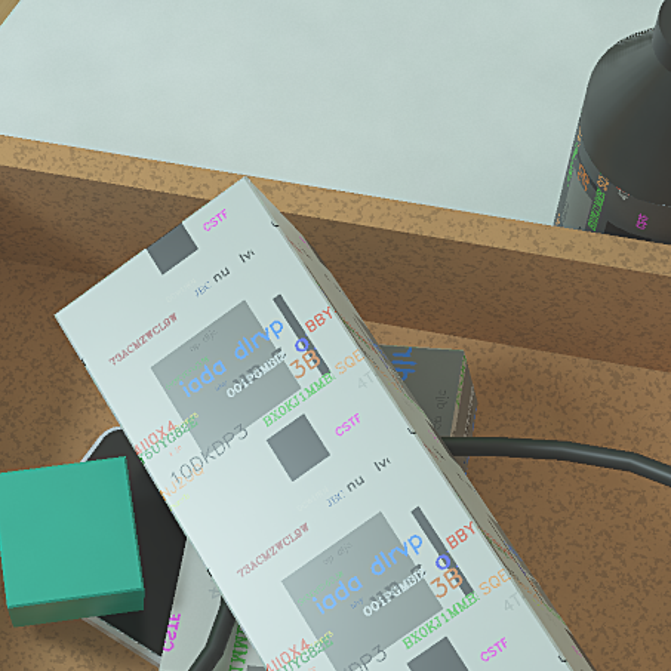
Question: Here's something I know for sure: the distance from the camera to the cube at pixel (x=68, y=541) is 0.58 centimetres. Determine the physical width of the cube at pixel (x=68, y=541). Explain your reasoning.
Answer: 0.58 centimetres can't be right, so I'll go by the picture.
Distance from the camera: about 88.0 cm
Edges: (0, 551), (135, 533)
Size in the image = sqrt((135 - 0)^2 + (551 - 533)^2) = 136 px
Focal length: about 2580 px
Real size = distance from the camera * size in the image / focal length = 88.0 * 136 / 2580 = 4.6 cm
